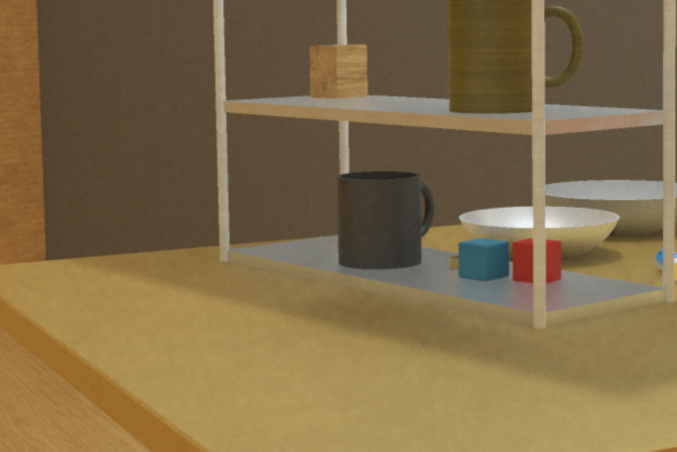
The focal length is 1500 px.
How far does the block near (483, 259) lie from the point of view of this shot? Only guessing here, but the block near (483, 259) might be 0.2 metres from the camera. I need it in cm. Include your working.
Real size ≈ 4.5 cm
Opposite edges: (459, 259), (508, 259)
Size in pixels = 508 − 459 = 49 px
Depth = focal length × real size ÷ size in pixels = 1500 × 4.5 ÷ 49 = 137.8 cm
